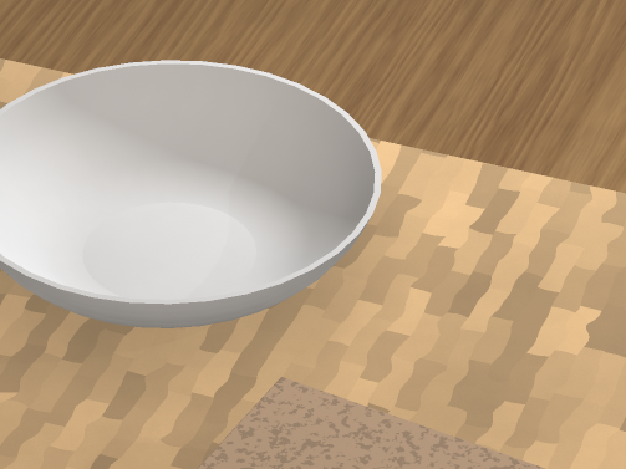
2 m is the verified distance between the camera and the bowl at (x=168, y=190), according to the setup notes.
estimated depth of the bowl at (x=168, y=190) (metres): 2
